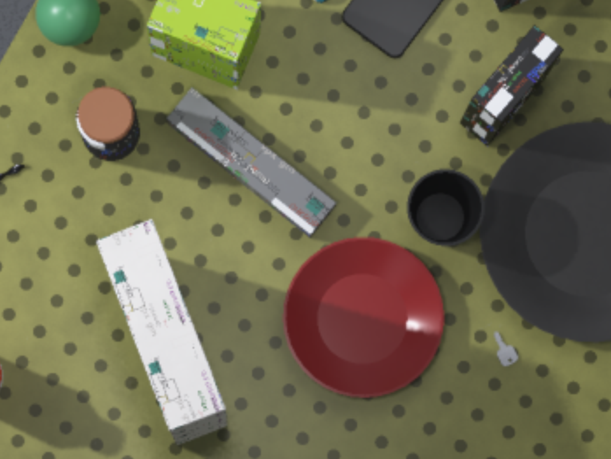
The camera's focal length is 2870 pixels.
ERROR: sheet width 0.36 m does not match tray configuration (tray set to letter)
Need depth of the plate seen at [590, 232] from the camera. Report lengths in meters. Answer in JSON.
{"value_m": 2.98}
